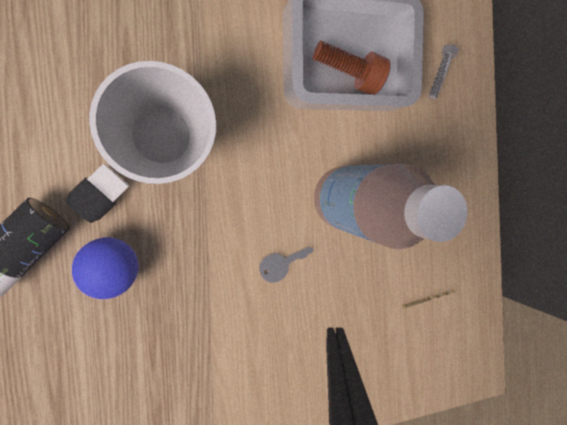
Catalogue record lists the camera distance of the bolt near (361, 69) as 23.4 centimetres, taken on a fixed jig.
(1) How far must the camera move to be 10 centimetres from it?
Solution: 13.4 centimetres
